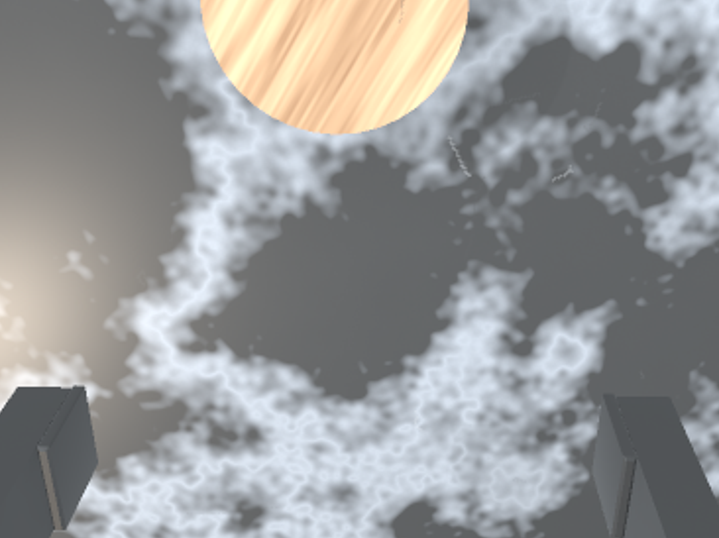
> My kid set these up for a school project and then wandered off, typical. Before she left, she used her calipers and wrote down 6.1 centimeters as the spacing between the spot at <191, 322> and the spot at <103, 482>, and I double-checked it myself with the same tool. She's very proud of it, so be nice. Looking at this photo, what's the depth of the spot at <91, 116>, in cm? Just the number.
22.2
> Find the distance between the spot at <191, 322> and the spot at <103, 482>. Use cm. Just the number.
6.1
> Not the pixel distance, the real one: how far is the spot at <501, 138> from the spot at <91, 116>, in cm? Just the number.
9.5
